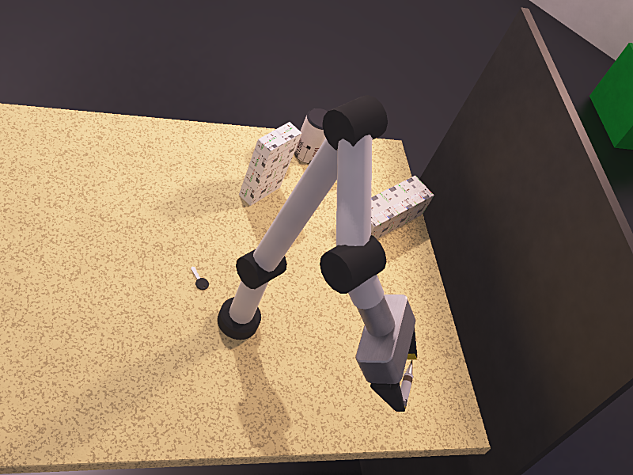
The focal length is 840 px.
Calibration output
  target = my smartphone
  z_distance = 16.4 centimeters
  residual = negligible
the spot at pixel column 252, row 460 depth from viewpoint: 149 centimeters
